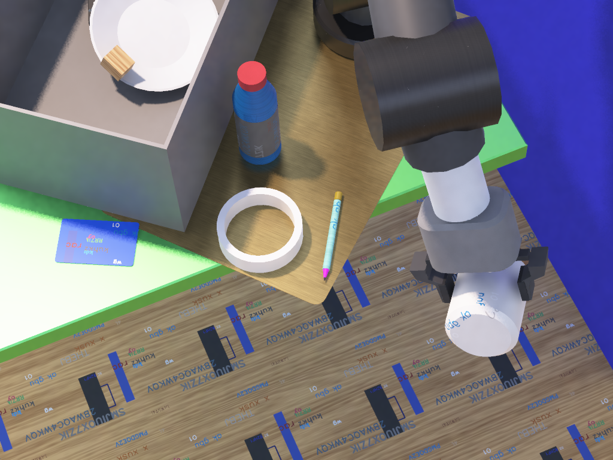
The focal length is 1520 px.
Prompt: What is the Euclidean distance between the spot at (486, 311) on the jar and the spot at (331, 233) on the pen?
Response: approximately 0.27m

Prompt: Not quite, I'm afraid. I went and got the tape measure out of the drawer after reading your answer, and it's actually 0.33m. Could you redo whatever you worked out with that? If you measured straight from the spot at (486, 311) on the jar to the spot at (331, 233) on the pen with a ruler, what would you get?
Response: 0.33m

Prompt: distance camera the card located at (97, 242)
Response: approximately 2.03m

